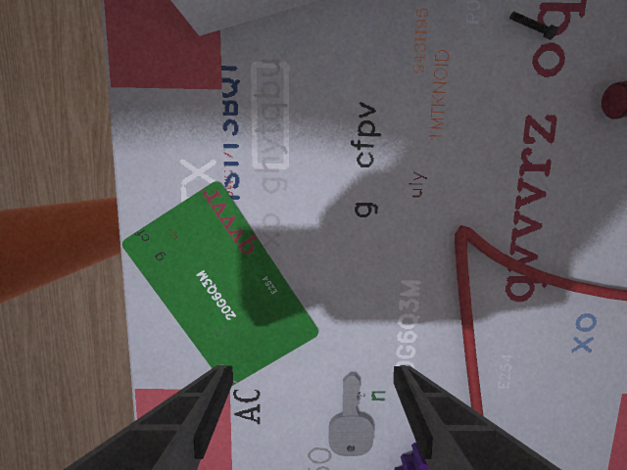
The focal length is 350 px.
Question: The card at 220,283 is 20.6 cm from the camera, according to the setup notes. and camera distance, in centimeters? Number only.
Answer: 20.6

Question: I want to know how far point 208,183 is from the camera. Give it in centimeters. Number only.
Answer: 19.7

